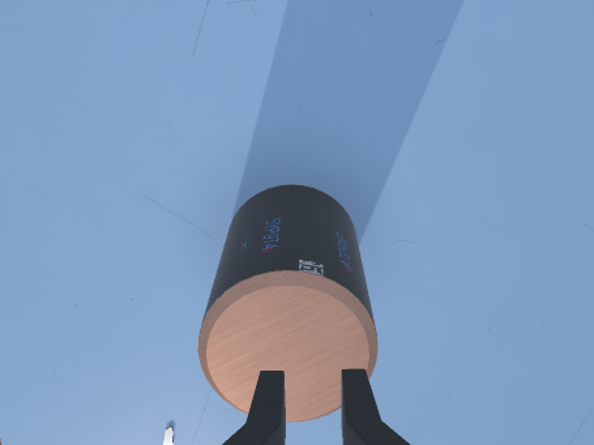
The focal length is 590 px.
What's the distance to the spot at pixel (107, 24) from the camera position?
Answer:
That's 0.296 m.
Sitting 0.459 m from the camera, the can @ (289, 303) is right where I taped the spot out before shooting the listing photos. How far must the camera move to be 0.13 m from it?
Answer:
That would be 0.329 m.
